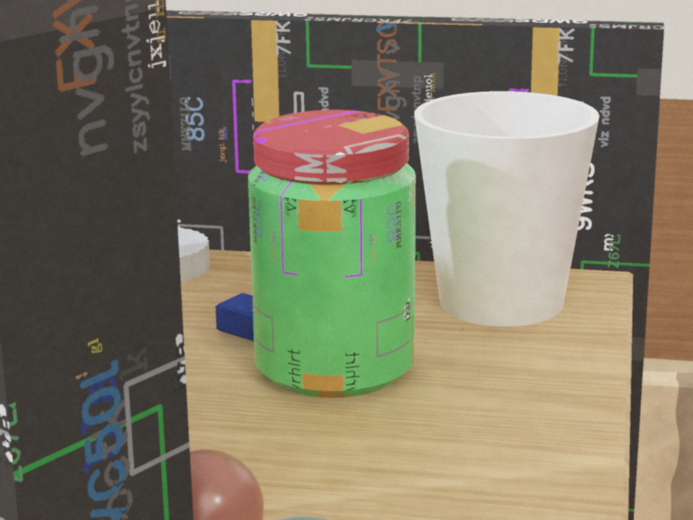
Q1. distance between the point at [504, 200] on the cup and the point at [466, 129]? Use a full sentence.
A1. A straight line from the point at [504, 200] on the cup to the point at [466, 129] would be 7.4 cm long.

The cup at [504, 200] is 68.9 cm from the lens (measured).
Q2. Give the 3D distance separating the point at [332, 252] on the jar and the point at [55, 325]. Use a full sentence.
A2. The straight-line distance between the point at [332, 252] on the jar and the point at [55, 325] is 20.8 cm.

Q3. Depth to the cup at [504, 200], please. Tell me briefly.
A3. The cup at [504, 200] is at a depth of 68.9 cm.

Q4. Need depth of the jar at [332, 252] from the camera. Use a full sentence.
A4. The z-distance from the camera to the jar at [332, 252] is 61.9 cm.

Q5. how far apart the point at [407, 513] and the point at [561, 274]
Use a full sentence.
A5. In the real scene, the point at [407, 513] and the point at [561, 274] are separated by 20.4 cm, point to point.

